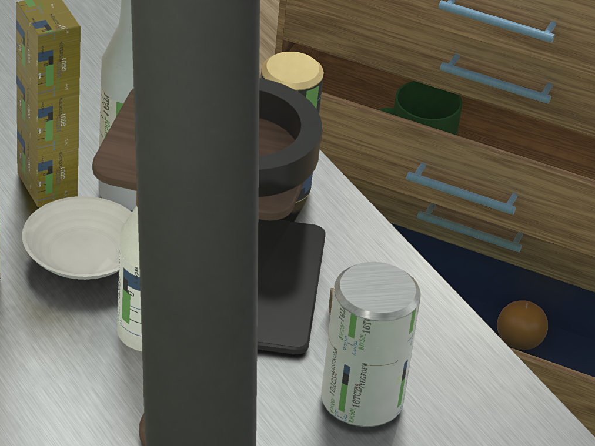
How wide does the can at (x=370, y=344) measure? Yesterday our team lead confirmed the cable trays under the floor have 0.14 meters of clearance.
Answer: 0.06 meters.
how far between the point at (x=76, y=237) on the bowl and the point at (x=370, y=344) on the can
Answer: 0.33 meters.
